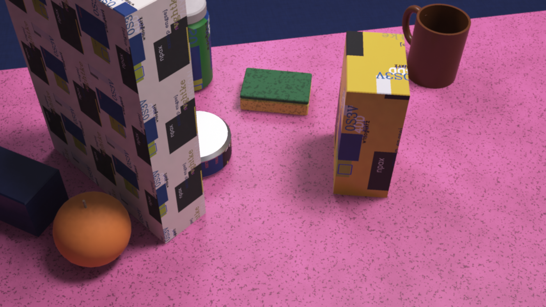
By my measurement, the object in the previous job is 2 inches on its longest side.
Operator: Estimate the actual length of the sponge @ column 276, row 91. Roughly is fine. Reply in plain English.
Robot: That's around 3 inches.
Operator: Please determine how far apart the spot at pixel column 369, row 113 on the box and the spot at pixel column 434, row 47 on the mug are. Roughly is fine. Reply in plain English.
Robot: It comes to 9 inches.
